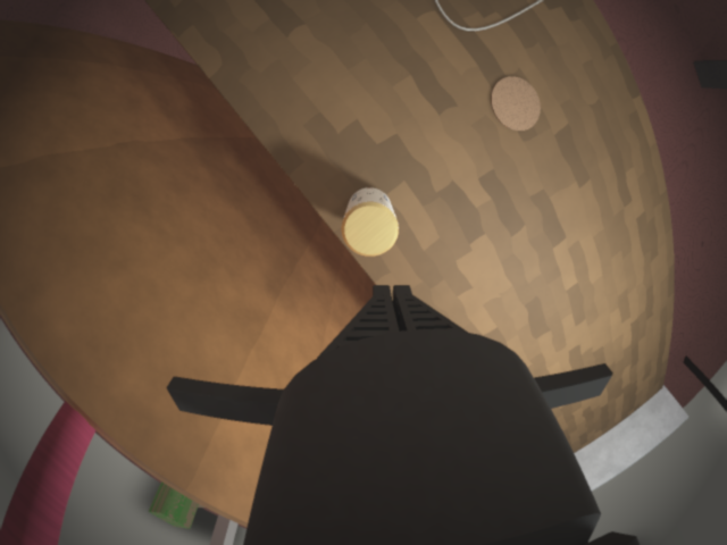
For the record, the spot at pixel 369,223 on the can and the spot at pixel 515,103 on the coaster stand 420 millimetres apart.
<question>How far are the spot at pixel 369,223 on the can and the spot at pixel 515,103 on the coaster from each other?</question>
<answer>420 millimetres</answer>
